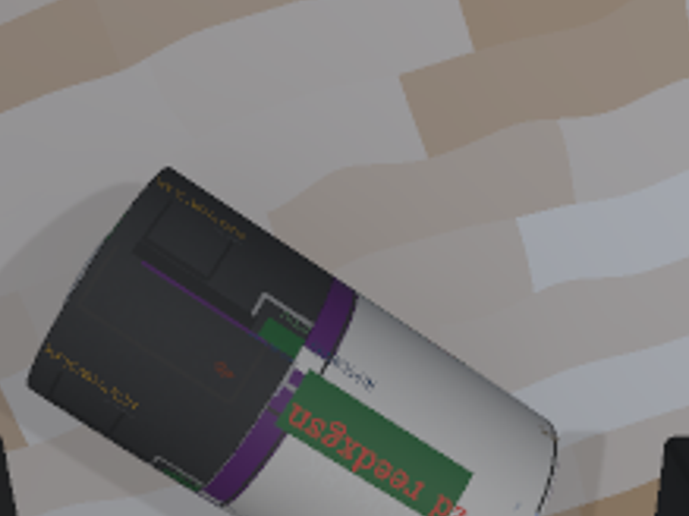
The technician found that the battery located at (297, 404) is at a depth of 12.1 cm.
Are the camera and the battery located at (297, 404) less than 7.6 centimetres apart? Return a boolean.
False
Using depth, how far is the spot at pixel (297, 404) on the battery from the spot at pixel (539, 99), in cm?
6.2 centimetres
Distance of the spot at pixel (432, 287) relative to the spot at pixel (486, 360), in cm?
1.6 centimetres
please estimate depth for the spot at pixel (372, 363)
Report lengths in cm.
12.6 centimetres
